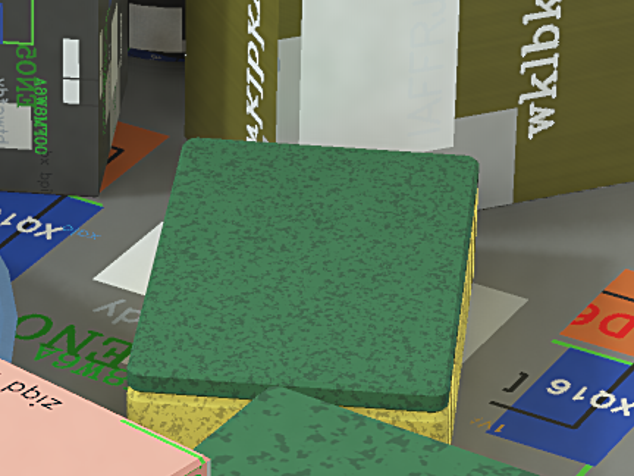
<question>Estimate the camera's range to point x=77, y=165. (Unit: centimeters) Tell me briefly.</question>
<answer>About 116.5 centimetres from the camera.</answer>
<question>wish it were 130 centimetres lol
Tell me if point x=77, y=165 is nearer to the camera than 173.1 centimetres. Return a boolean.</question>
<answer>true</answer>
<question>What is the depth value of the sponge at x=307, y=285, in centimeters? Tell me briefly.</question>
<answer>About 107.2 centimetres.</answer>
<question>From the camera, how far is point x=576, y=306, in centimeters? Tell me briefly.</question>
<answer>Roughly 112.9 centimetres.</answer>
